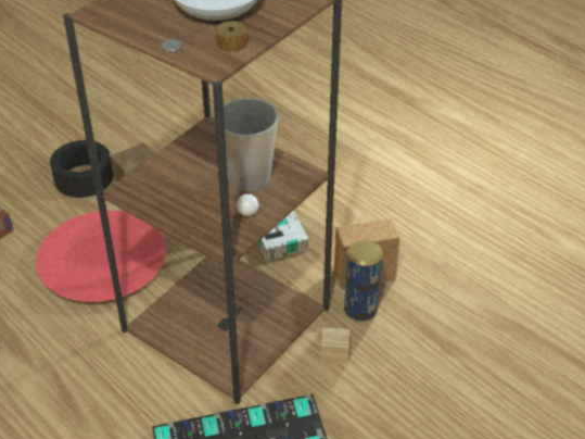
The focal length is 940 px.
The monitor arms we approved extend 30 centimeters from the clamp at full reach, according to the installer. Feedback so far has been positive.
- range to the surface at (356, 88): 195 centimeters.
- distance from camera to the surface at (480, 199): 170 centimeters.
